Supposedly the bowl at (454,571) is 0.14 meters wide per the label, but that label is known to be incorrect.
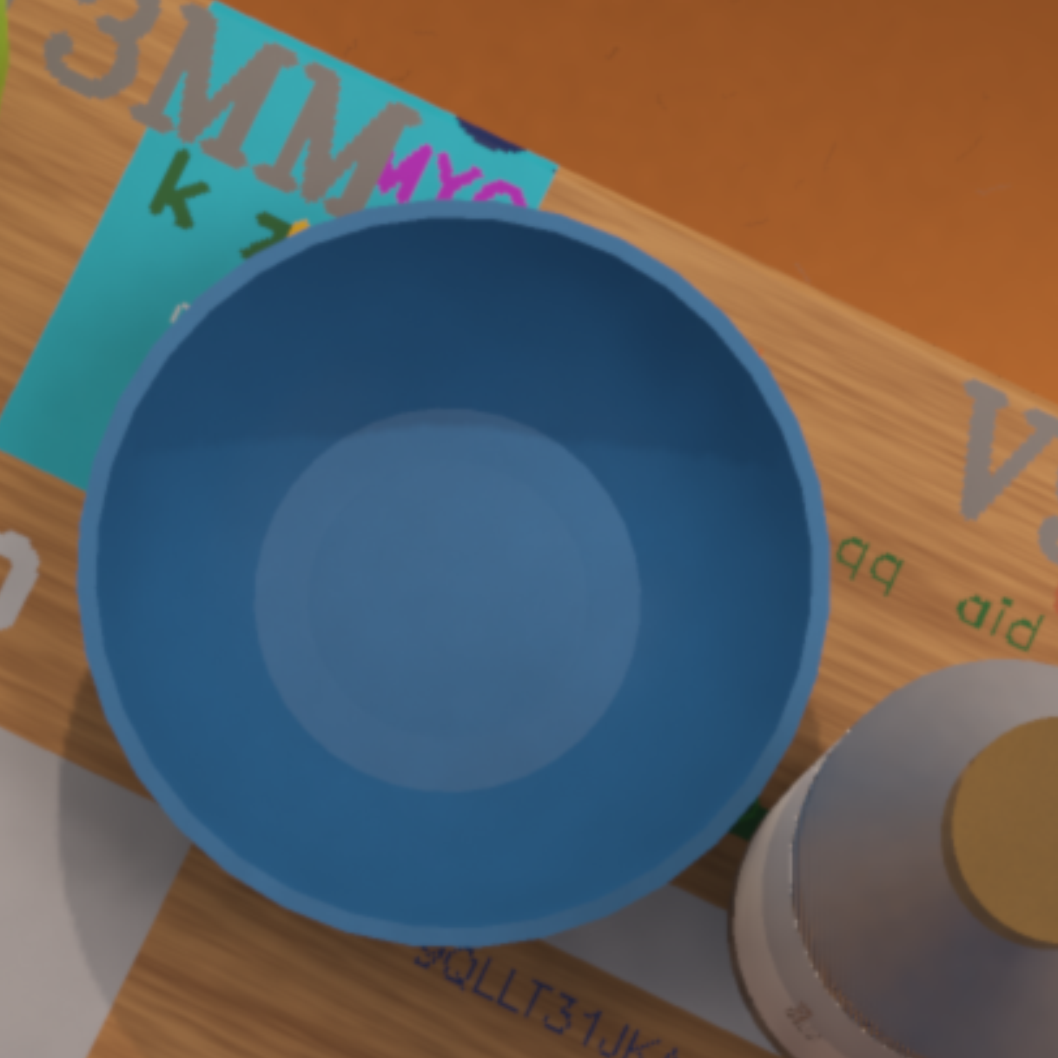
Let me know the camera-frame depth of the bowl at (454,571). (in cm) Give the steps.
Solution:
Real size ≈ 11.9 cm
Edge pixels: (100, 690), (809, 454)
Size in pixels = √((809 - 100)² + (690 - 454)²) = 747 px
Focal length ≈ 5370 px
Depth = focal length × real size / size in pixels = 5370 × 11.9 / 747 = 85.5 cm
